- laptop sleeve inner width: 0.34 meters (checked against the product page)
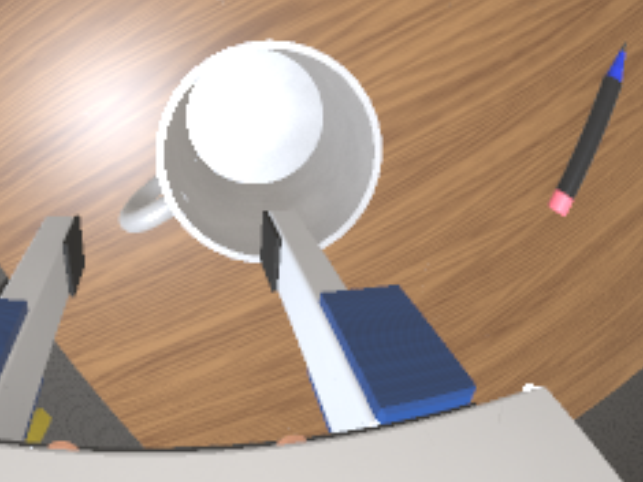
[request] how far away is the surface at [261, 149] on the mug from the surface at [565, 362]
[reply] That's roughly 0.354 meters.
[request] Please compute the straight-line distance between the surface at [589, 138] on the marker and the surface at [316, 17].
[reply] ~0.215 meters
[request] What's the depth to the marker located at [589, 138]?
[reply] 0.298 meters, roughly.
